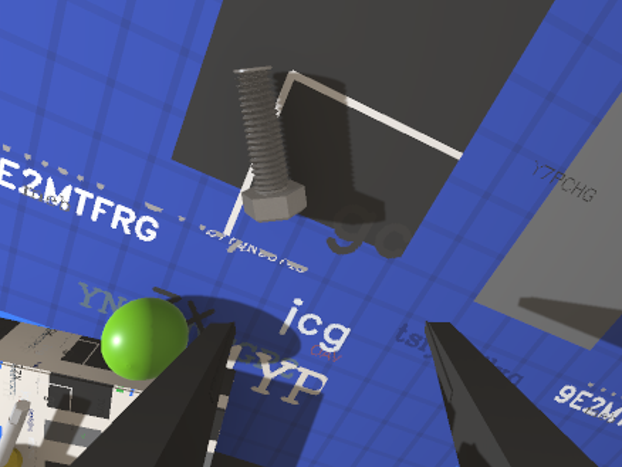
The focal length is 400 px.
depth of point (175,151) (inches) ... 7.3
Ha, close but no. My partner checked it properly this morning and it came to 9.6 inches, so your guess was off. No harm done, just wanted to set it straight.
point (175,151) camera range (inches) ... 9.6
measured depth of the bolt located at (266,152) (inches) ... 8.6
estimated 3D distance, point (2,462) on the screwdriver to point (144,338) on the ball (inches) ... 5.4
